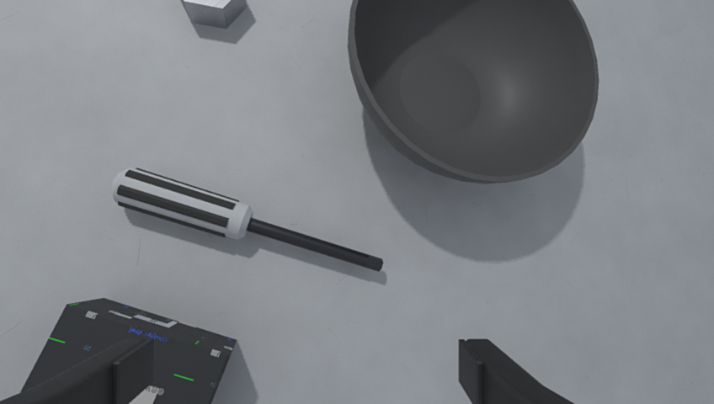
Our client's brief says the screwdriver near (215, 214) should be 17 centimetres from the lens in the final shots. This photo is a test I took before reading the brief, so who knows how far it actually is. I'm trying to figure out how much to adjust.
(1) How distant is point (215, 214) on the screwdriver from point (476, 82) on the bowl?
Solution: 20.9 centimetres
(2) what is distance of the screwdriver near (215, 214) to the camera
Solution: 20 centimetres
